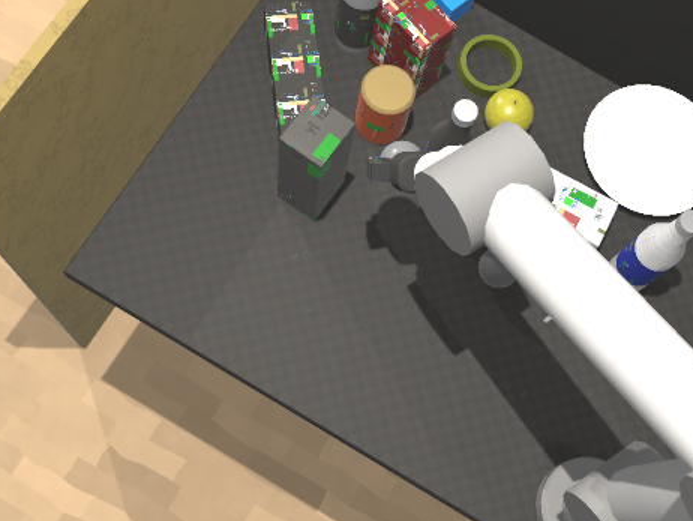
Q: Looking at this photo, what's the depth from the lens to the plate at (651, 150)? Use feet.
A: 4.8
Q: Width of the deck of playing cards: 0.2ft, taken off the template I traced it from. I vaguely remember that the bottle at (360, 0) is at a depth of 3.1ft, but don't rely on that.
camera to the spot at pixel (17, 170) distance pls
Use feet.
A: 4.4
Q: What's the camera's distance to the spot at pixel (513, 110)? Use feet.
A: 4.6
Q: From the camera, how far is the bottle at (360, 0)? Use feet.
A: 4.4
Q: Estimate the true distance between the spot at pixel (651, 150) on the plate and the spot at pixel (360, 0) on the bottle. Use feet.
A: 1.6
